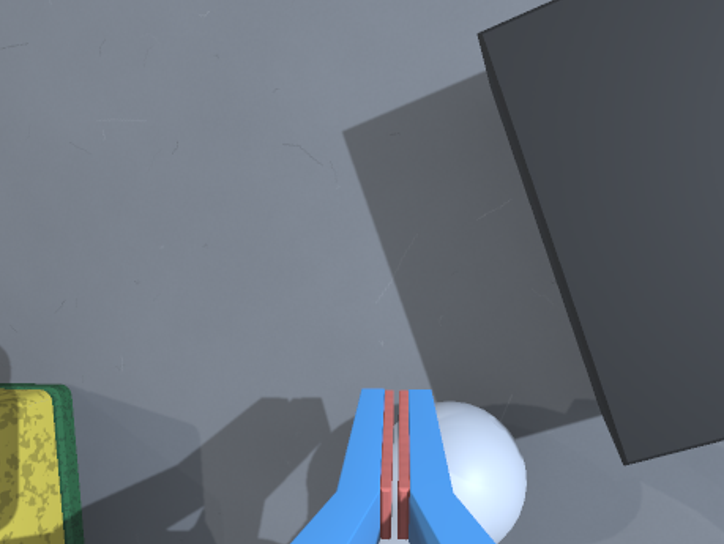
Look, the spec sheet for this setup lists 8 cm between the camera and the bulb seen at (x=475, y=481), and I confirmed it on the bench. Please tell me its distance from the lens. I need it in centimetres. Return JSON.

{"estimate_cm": 8}

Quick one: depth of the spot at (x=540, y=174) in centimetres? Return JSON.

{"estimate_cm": 7.2}

